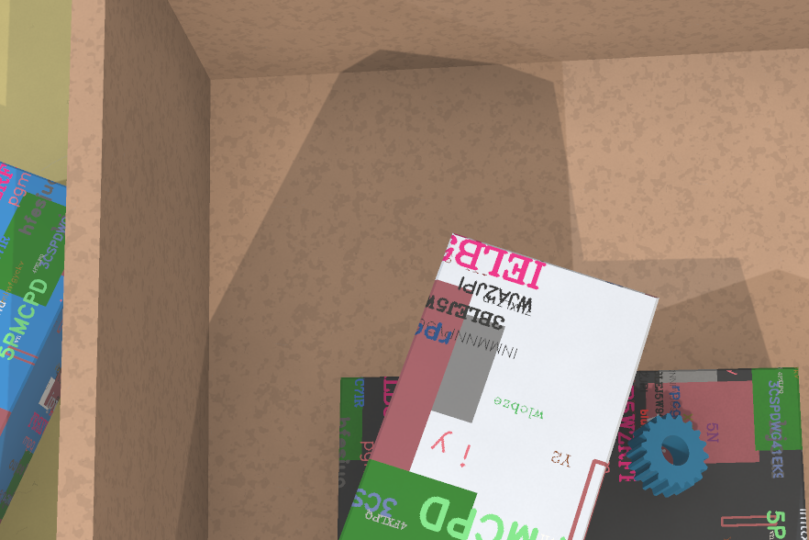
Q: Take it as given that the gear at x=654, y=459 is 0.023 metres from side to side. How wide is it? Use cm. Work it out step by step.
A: Physical size = 2.3 cm (your figure)
No estimate is needed, so the answer is 2.3 cm.
